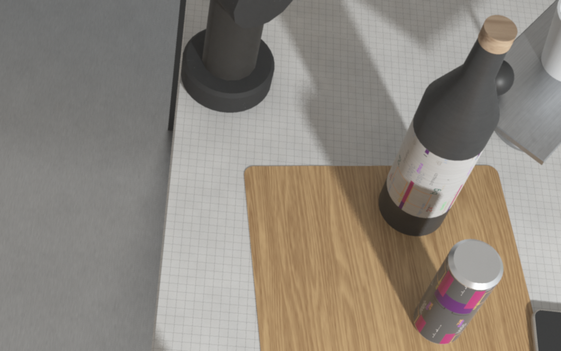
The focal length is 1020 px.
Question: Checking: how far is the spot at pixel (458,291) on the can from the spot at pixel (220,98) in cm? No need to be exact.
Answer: ~36 cm

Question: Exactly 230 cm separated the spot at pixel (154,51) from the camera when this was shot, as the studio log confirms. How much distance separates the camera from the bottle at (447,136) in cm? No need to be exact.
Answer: ~92 cm

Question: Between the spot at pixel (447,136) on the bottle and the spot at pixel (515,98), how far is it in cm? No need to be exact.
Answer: ~16 cm

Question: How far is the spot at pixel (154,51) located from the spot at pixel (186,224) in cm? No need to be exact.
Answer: ~132 cm

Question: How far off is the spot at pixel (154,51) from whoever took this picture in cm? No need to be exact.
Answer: 230 cm

